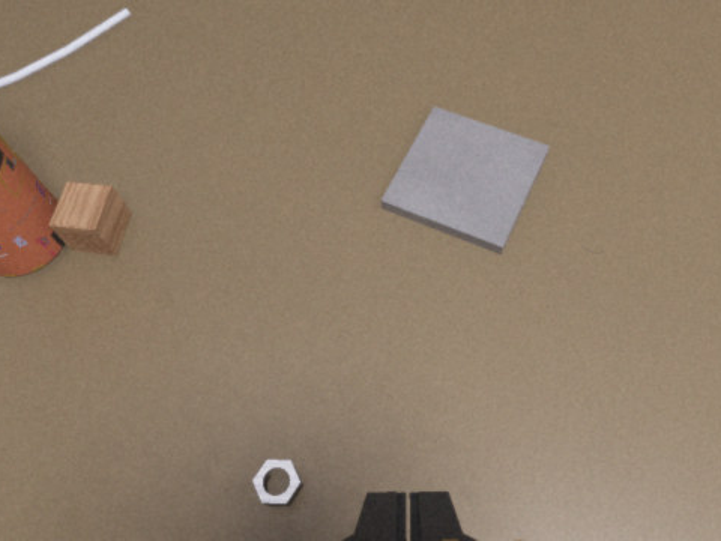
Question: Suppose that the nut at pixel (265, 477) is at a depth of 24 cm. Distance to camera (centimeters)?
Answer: 24 cm

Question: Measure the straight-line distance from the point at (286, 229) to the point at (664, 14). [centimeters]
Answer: approx. 20.9 cm

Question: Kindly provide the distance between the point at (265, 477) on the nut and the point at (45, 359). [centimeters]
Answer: approx. 10.1 cm

